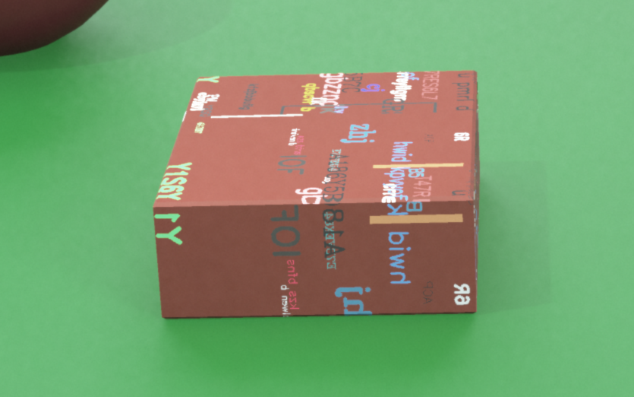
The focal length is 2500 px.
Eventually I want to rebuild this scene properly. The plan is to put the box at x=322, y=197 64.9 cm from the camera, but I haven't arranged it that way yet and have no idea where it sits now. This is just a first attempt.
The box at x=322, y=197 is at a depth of 55.2 cm.
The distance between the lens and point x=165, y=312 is 56.3 cm.
